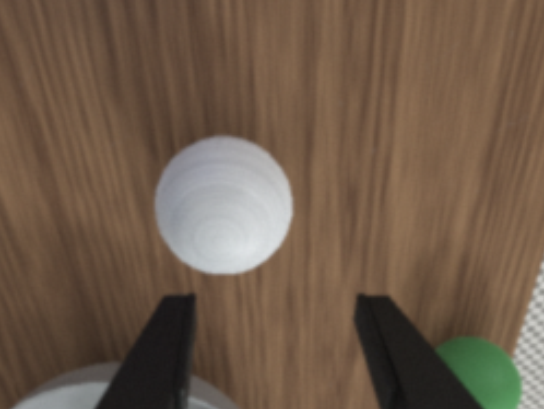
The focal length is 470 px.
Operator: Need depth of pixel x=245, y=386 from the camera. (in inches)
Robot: 14
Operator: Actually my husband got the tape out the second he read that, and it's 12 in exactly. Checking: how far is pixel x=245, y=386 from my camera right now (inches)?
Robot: 12
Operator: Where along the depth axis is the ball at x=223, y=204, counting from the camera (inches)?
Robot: 7
